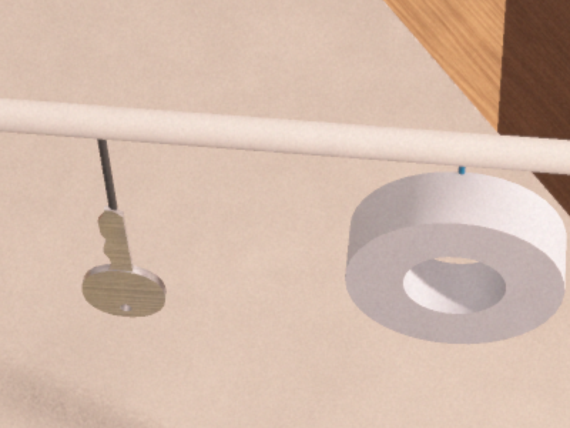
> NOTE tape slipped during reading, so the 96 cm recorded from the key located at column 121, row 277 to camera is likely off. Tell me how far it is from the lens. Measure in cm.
76.4 centimetres
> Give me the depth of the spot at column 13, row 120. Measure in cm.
69.6 centimetres
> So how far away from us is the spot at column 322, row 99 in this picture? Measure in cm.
124.6 centimetres
